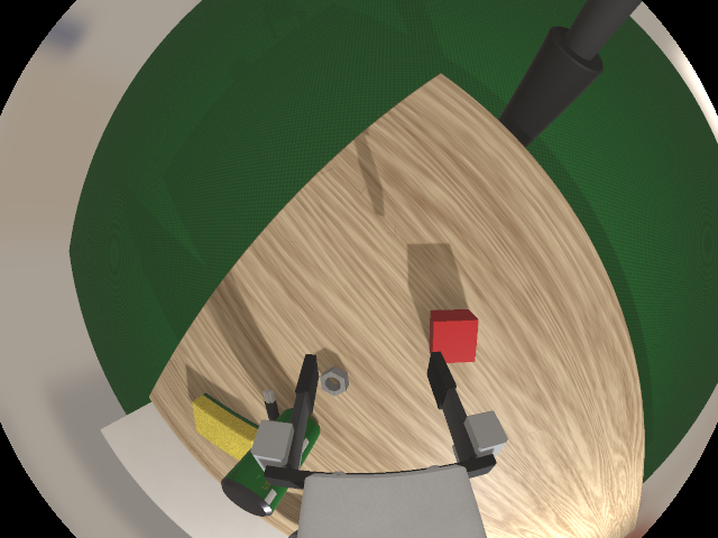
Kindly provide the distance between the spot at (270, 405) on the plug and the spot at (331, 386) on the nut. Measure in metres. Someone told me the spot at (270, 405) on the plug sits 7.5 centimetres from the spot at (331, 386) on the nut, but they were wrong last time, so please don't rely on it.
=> 0.087 metres.
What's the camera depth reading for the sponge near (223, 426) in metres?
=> 0.246 metres.
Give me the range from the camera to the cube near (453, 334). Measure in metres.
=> 0.174 metres.
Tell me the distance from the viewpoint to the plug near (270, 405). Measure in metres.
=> 0.245 metres.
